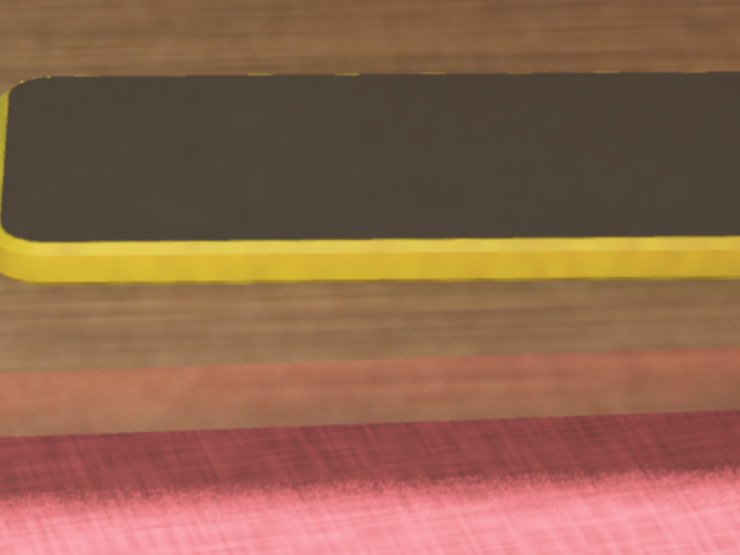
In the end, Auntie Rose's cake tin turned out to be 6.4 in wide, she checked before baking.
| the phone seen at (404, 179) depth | 35 in |
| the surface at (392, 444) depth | 33 in |
